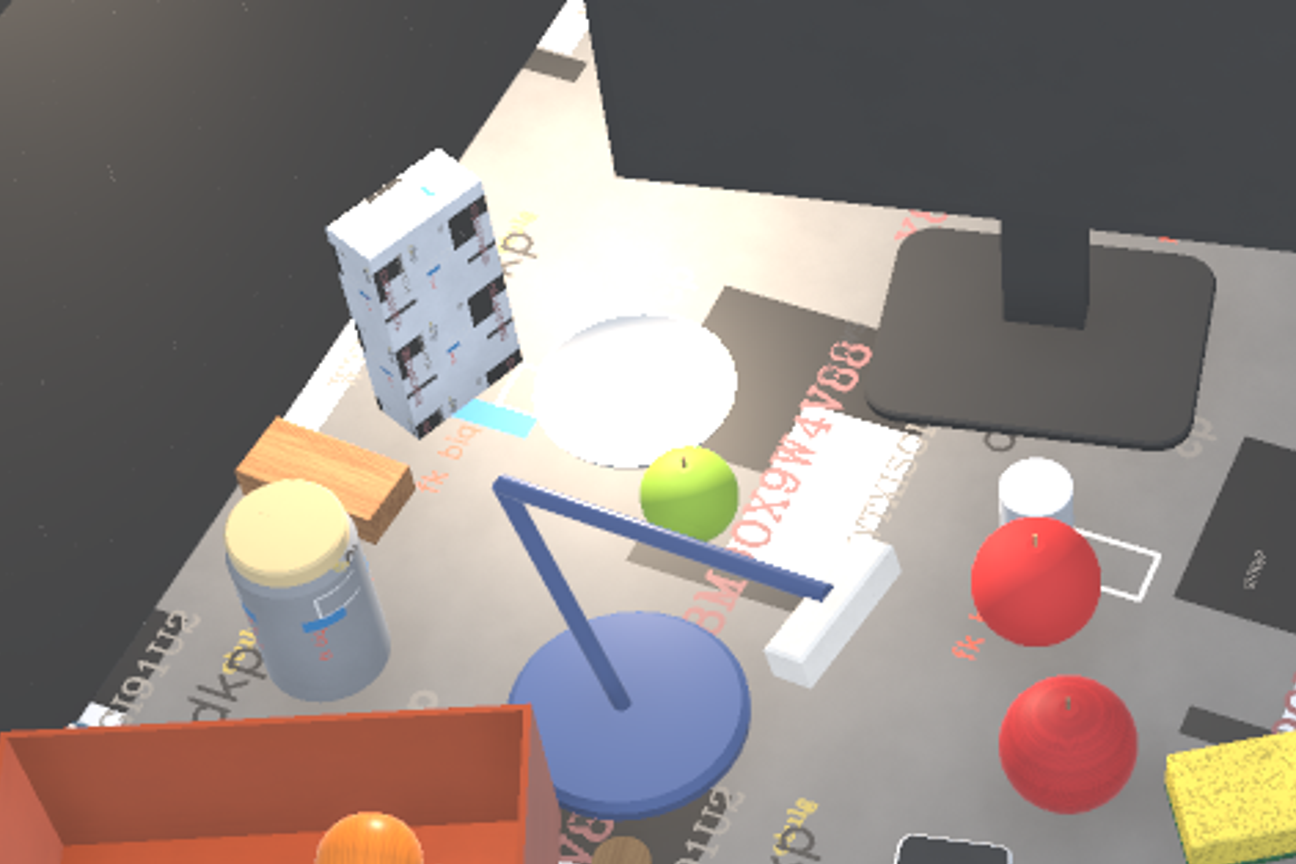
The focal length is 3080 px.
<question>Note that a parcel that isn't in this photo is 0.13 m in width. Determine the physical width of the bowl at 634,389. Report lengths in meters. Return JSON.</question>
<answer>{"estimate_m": 0.13}</answer>
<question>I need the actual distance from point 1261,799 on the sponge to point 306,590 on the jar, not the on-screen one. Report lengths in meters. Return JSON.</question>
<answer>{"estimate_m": 0.58}</answer>
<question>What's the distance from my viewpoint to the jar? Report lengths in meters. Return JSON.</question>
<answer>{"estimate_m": 1.81}</answer>
